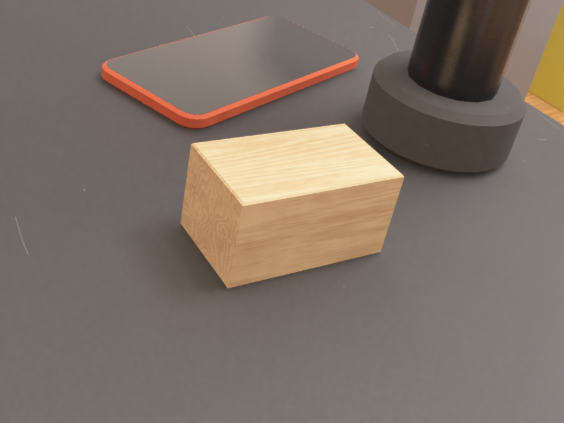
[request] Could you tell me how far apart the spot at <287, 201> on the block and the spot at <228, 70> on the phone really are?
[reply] About 174 mm.
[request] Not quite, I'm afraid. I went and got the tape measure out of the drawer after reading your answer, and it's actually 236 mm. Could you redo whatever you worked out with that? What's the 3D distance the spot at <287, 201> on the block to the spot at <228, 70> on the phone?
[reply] 236 mm.
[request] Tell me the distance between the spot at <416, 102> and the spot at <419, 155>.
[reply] About 37 mm.
